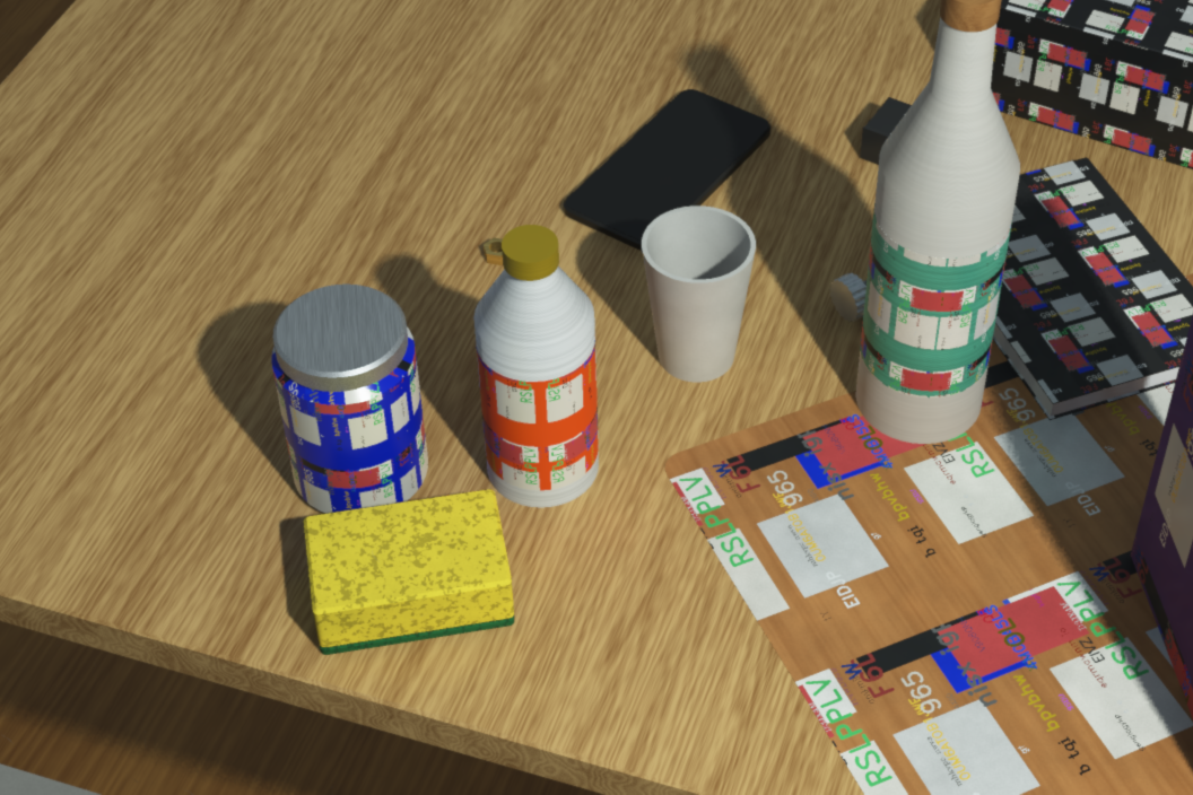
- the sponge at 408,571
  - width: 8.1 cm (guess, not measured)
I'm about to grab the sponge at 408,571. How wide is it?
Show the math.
Distance: about 110.8 cm
Opposite edges: (311, 586), (506, 556)
Size in the image = sqrt((506 - 311)^2 + (586 - 556)^2) = 197 px
Focal length: about 2070 px
Actual size = distance * size in the image / focal length = 110.8 * 197 / 2070 = 10.5 cm
